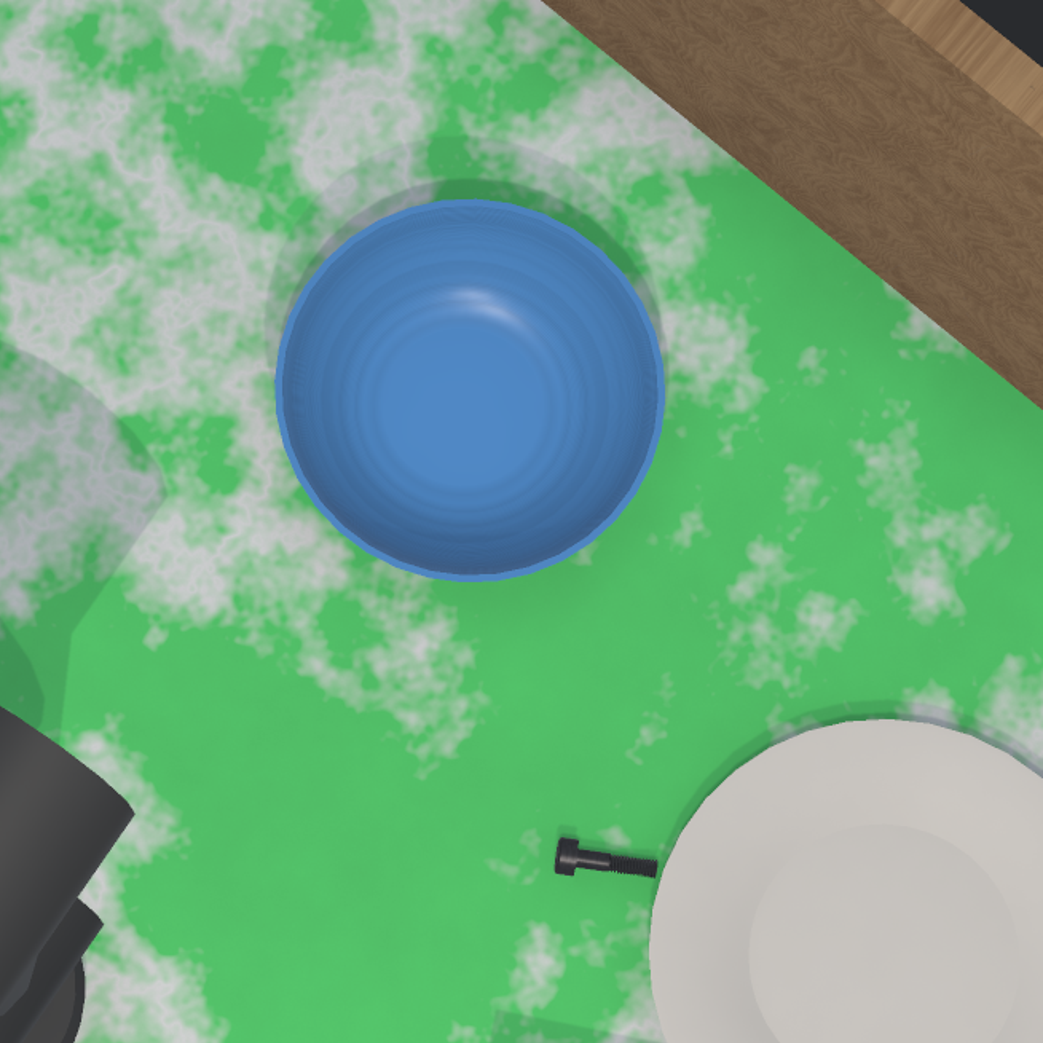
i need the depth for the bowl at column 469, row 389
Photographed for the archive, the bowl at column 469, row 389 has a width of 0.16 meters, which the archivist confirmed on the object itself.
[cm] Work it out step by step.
Actual size ≈ 16.0 cm, as given
Edges: (275, 390), (664, 390)
Size in pixels = 664 - 275 = 389 px
Focal length ≈ 5940 px
Depth = focal length · actual size / size in pixels = 5940 · 16.0 / 389 = 244.3 cm
